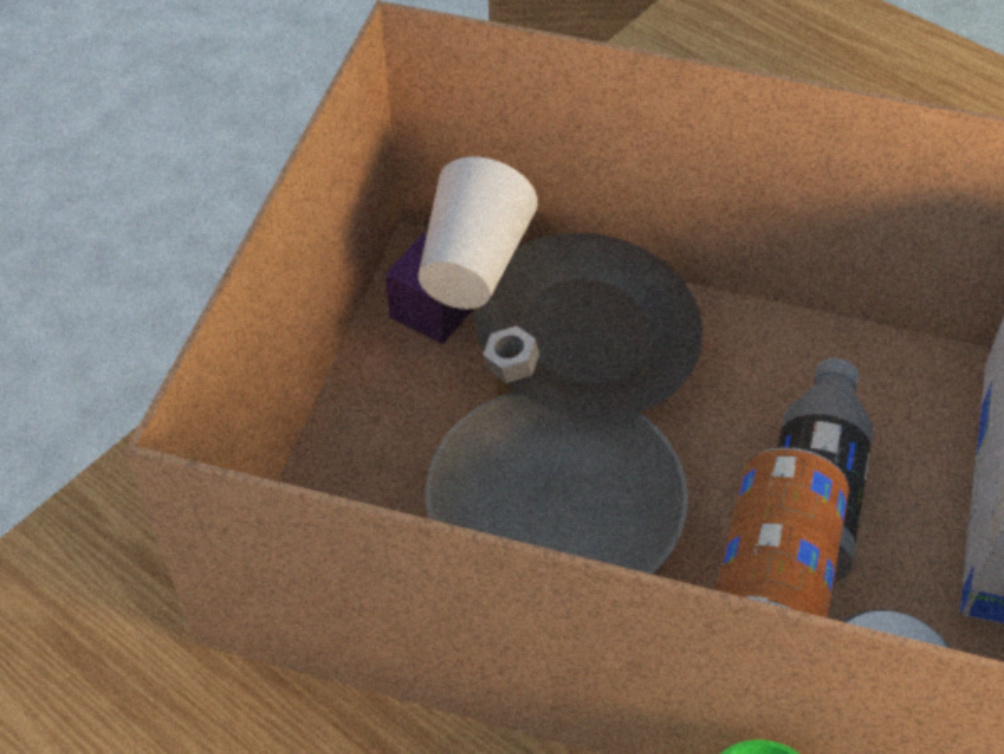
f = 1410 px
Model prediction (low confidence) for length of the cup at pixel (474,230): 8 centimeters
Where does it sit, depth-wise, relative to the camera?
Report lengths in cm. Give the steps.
Actual size ≈ 10.6 cm
Opposite edges: (434, 298), (502, 163)
Apparent size = √((502 − 434)² + (298 − 163)²) = 151 px
Distance from the camera = focal length × actual size / apparent size = 1410 × 10.6 / 151 = 99.0 cm
